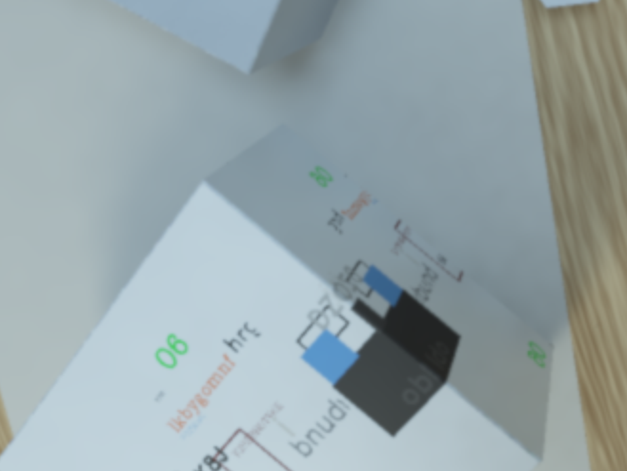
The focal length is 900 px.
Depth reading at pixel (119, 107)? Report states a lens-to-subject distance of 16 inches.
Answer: 16 inches
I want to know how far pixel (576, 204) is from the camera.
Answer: 14.2 inches
